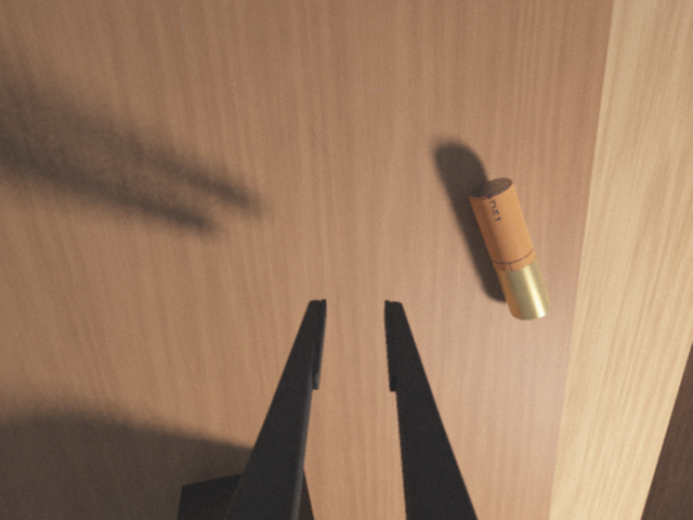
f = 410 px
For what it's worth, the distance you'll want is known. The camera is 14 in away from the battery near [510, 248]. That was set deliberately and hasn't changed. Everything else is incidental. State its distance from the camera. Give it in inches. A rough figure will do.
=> 14 in.
